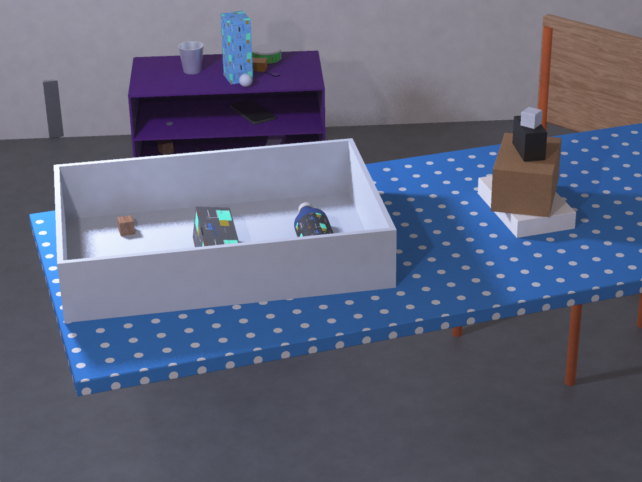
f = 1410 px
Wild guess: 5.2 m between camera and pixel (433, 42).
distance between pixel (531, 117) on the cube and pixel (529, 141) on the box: 0.05 m.
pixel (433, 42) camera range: 5.18 m.
